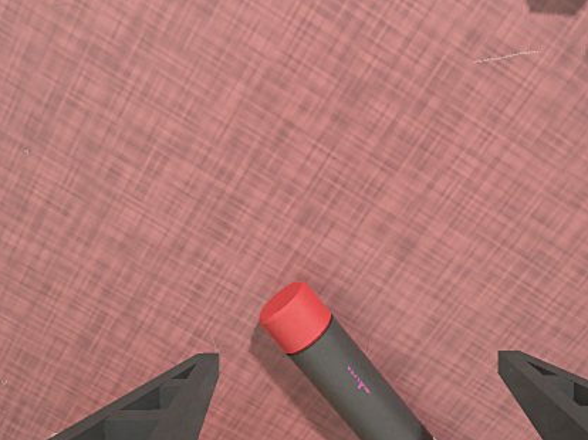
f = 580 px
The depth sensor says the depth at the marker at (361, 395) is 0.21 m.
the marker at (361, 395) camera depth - 0.21 m.
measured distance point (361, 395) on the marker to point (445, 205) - 0.07 m.
